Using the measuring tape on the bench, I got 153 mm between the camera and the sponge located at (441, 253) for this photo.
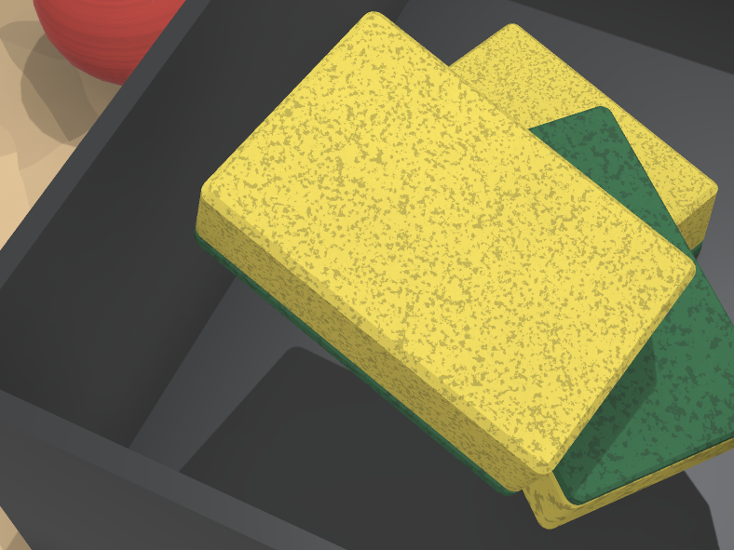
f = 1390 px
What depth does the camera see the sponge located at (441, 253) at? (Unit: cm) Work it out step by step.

Depth: about 15.3 cm, as given
So the depth is 15.3 cm.
